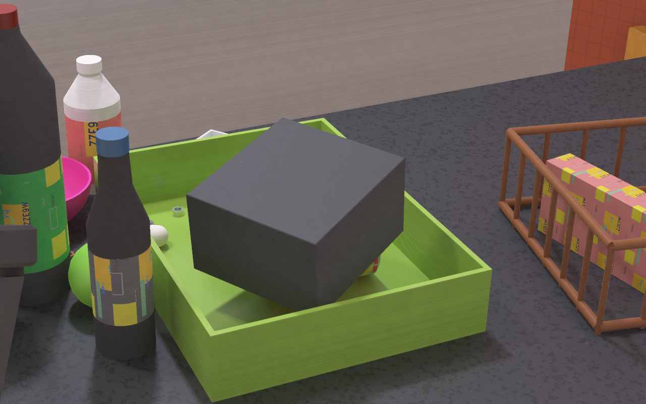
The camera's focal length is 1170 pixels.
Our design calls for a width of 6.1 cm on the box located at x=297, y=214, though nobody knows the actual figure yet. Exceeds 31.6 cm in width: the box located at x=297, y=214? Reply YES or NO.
NO
